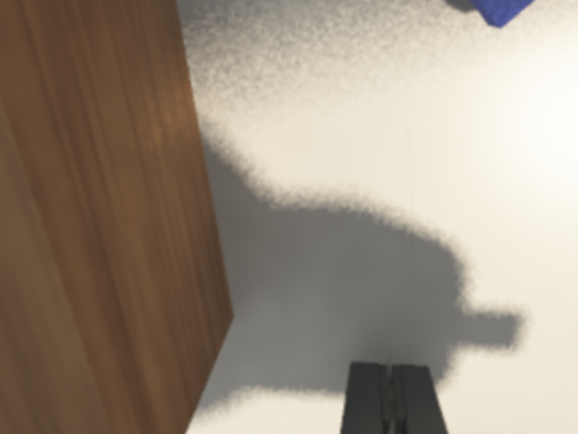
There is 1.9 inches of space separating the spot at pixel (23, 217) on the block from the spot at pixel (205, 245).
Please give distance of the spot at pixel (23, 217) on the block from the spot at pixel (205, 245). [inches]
It's 1.9 inches, as stated.
